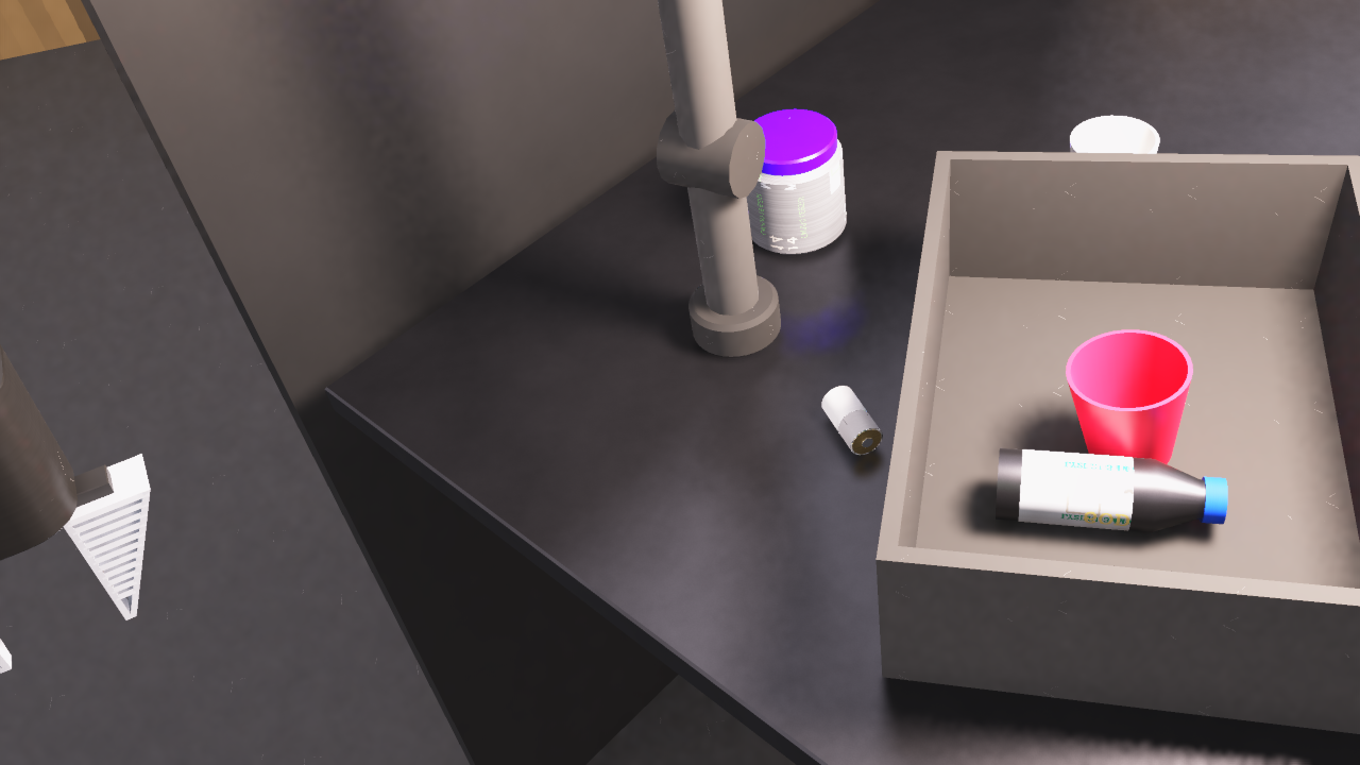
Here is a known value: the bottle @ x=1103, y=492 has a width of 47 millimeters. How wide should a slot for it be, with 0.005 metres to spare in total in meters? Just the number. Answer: 0.052
